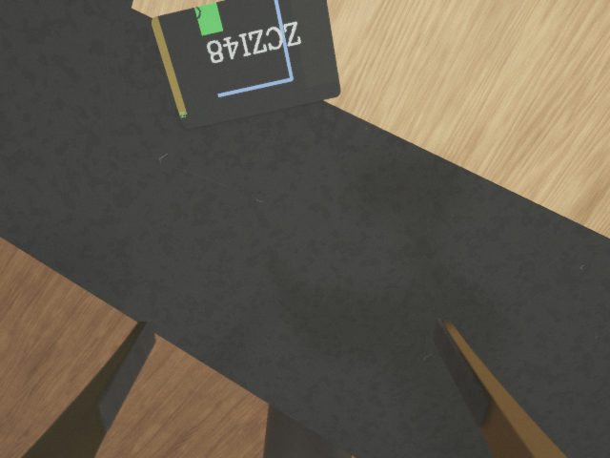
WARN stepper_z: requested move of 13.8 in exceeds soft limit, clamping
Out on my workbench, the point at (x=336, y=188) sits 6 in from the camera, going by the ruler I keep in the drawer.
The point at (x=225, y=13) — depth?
5.1 in.
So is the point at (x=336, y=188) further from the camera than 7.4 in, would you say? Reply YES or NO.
NO.
